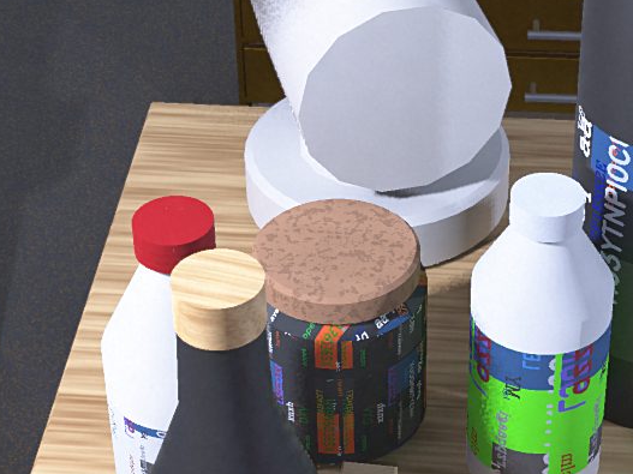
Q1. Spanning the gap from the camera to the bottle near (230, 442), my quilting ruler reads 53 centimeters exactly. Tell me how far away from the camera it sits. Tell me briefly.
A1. The stated value is 53 centimeters.

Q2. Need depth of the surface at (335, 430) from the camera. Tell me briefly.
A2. It's 71 centimeters away.

